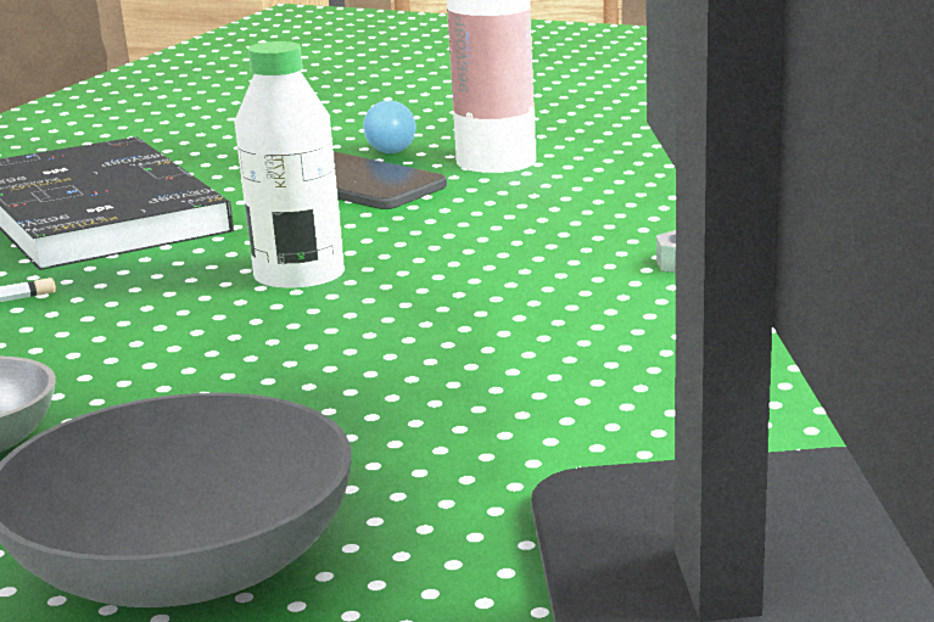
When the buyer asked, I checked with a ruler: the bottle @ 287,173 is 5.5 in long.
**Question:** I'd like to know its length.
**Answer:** 5.5 in

